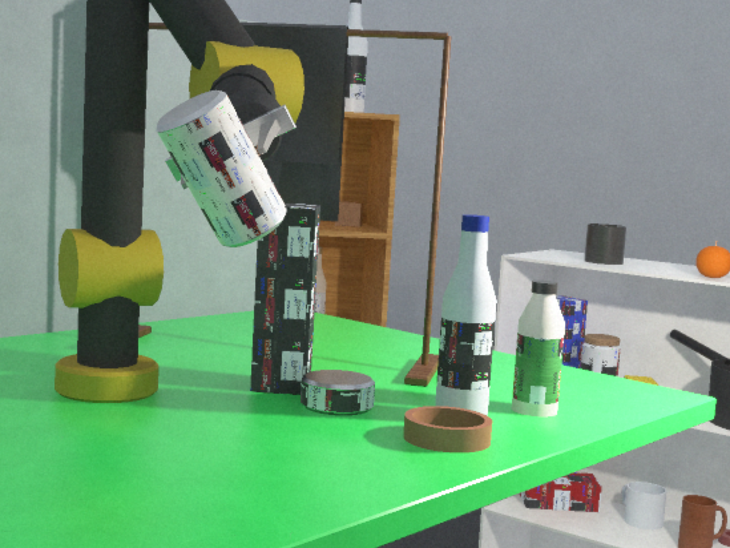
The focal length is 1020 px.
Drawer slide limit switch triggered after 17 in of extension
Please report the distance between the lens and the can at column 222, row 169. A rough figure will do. About 33 in
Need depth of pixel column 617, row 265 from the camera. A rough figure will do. About 86 in
